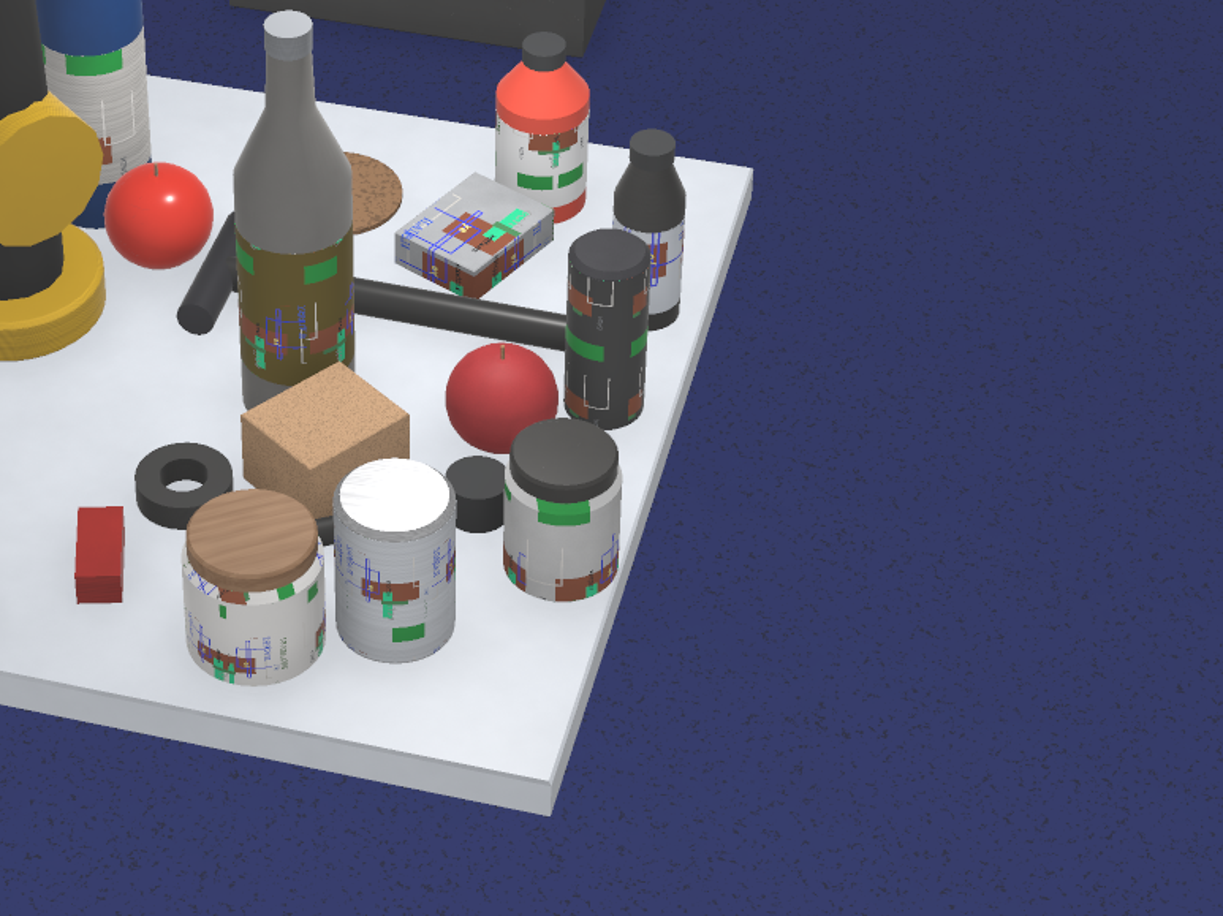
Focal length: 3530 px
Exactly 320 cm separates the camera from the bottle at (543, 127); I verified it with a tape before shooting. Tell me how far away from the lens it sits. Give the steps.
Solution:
Depth ≈ 320.0 cm (from the question)
So the depth is 320.0 cm.
